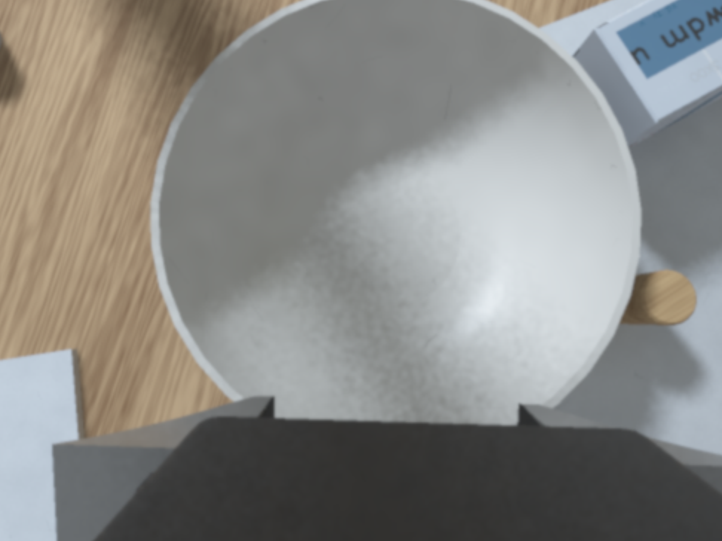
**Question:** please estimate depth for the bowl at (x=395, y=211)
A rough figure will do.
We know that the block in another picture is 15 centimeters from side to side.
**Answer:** 21 centimeters

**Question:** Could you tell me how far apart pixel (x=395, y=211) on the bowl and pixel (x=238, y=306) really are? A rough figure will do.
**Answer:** 9 centimeters

